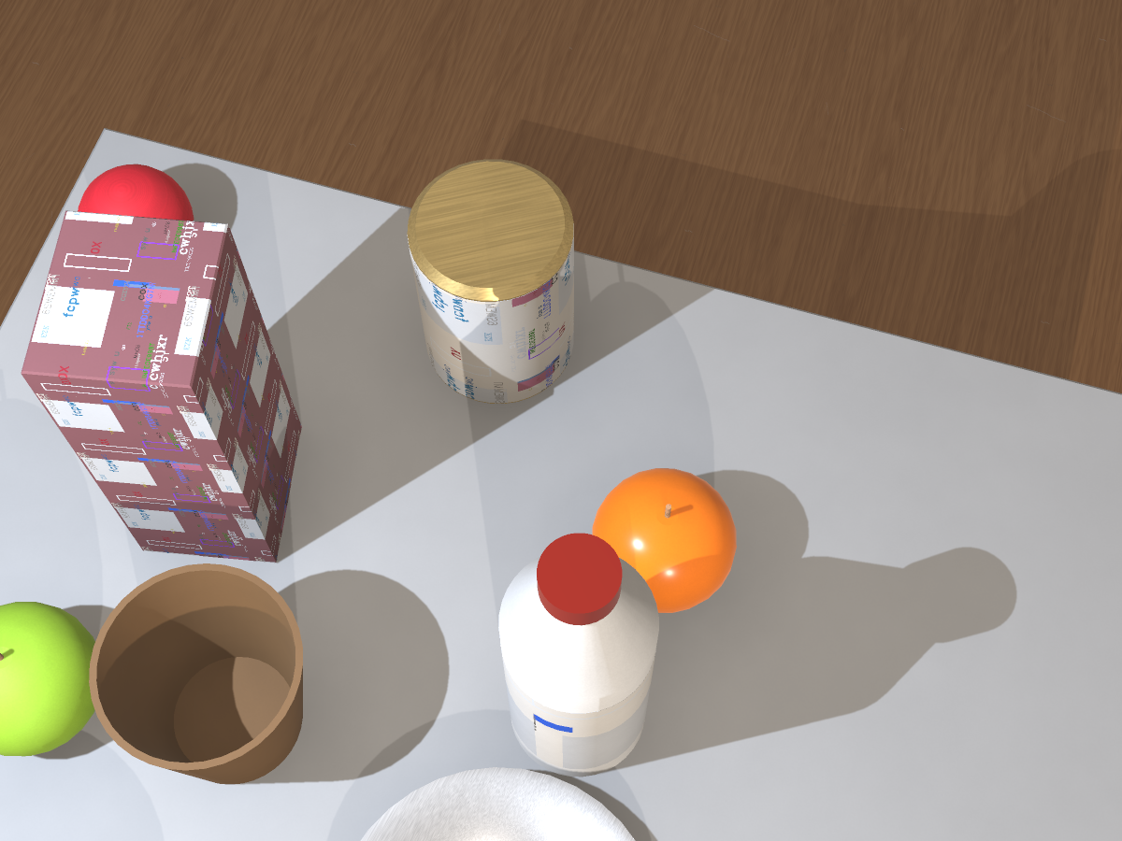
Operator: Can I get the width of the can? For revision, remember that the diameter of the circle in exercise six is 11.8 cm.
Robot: 7.1 cm.
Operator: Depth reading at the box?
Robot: 58.2 cm.
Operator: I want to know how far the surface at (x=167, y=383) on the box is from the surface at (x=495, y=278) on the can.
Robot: 16.4 cm.
